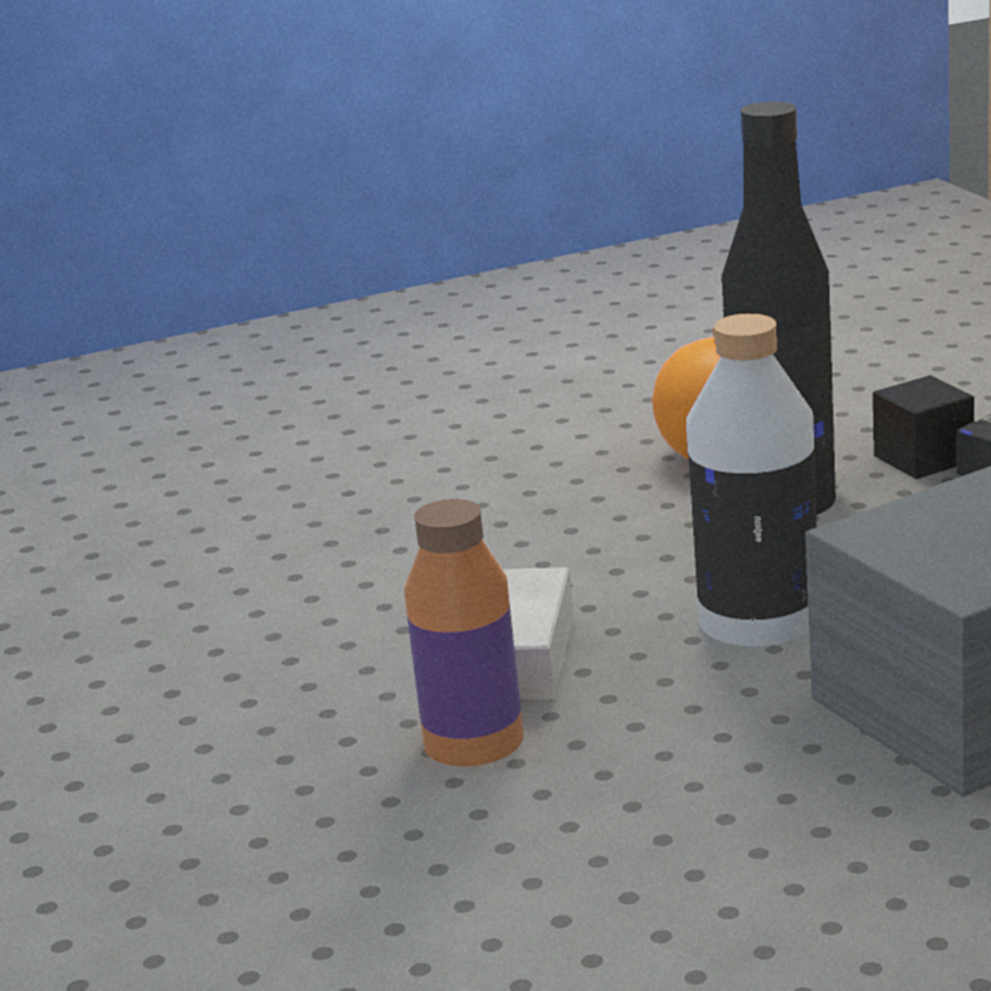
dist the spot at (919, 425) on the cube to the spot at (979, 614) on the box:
34 centimeters
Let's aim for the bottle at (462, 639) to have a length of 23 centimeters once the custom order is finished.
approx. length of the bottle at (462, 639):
13 centimeters
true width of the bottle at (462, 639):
5 centimeters
